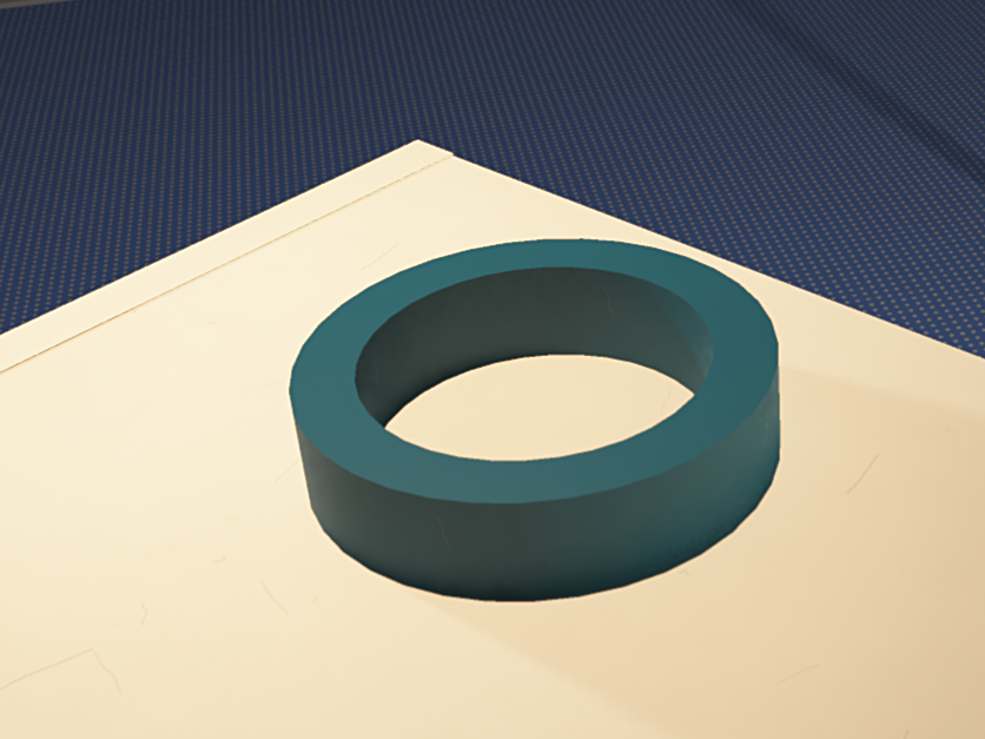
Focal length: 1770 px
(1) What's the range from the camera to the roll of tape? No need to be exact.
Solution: roughly 0.33 m
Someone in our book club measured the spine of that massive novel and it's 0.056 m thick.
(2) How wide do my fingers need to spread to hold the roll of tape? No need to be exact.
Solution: roughly 0.1 m
